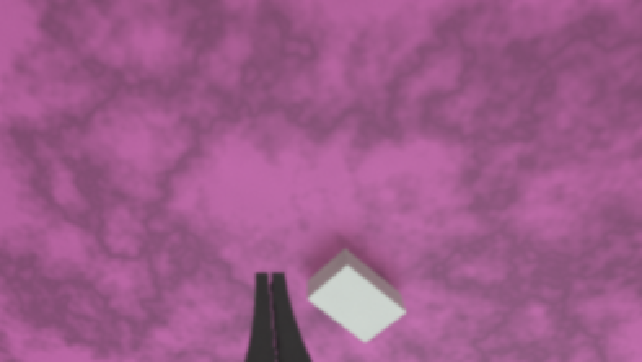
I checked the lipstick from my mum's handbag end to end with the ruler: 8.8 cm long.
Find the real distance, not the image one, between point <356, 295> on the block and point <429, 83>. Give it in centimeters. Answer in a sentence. It comes to 9.9 centimeters.
